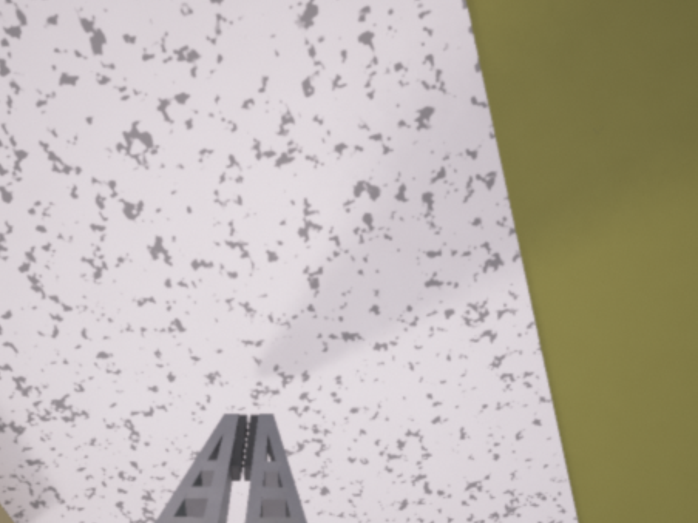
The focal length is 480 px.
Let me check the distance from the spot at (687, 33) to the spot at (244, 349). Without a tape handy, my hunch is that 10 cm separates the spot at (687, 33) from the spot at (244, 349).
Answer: Approx. 13.9 cm
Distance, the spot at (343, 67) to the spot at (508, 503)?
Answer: Approx. 16 cm
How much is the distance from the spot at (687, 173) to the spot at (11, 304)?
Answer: Approx. 18.8 cm
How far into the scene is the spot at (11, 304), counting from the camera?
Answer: Approx. 12.7 cm
